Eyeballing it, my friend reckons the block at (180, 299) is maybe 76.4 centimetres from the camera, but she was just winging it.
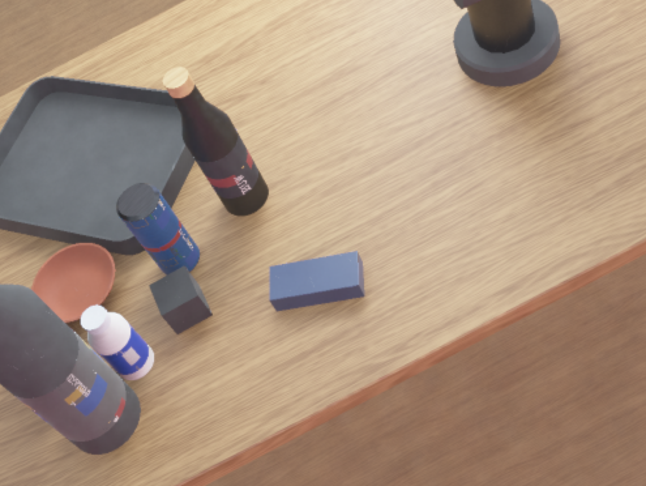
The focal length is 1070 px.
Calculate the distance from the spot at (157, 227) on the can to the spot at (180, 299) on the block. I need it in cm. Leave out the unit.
8.7
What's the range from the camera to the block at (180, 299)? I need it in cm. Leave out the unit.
123.3
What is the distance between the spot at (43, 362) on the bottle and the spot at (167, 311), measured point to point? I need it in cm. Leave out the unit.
20.6
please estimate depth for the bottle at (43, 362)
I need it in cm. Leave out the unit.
105
